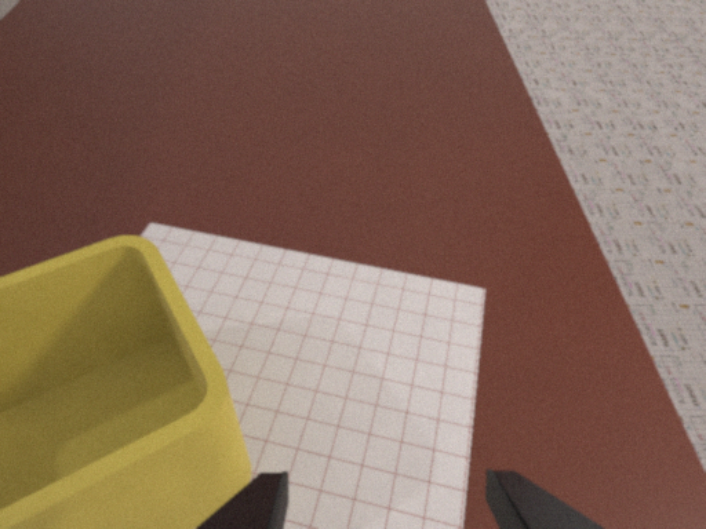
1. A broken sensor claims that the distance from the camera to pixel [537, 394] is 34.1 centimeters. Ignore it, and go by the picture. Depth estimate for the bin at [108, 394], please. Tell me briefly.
It's about 26.7 centimeters away.
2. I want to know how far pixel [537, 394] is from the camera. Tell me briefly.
I'd estimate 27.8 centimeters.
